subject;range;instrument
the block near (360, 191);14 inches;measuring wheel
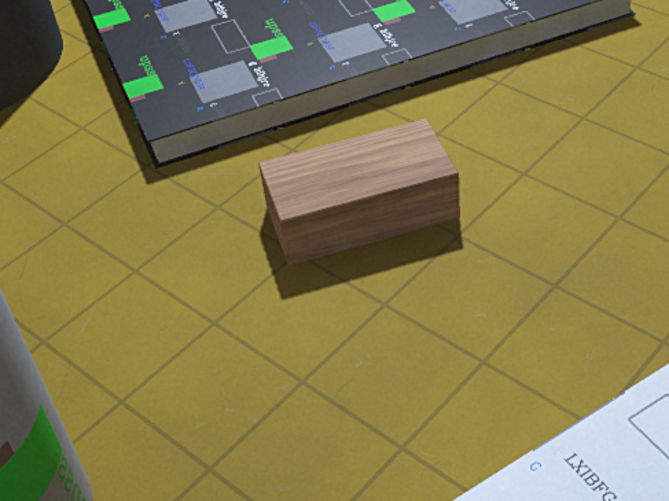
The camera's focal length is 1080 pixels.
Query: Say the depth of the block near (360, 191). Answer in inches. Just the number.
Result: 14
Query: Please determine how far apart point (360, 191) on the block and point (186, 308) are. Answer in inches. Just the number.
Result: 2.7
